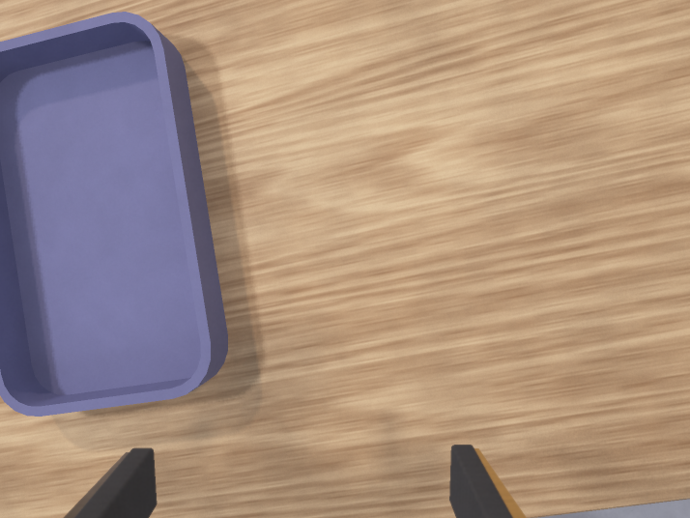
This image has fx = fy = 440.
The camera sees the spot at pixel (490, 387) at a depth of 25.9 cm.
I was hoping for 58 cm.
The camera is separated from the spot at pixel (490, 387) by 25.9 cm.
